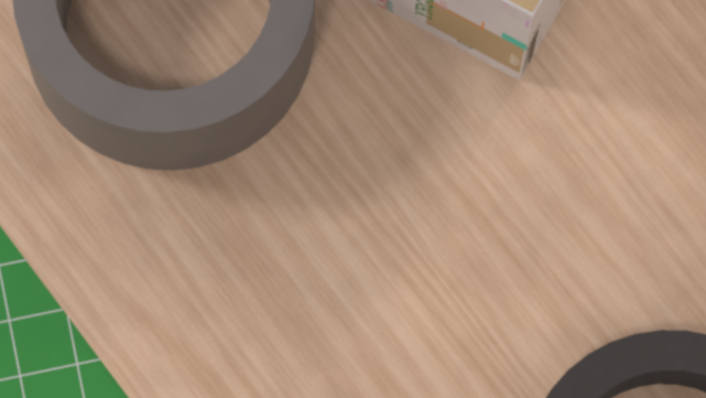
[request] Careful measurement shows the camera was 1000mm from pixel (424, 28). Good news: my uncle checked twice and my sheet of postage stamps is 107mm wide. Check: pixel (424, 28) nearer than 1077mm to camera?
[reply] Yep
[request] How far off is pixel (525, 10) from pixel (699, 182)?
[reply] Pixel (699, 182) and pixel (525, 10) are 99mm apart.
